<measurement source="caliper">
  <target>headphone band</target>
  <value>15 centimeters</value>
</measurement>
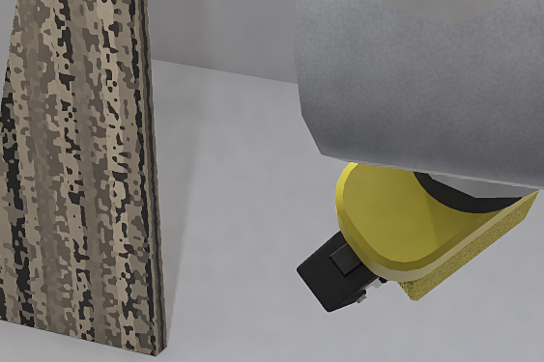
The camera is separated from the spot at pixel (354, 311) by 263 centimeters.
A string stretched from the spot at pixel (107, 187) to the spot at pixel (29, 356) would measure 39 centimeters.
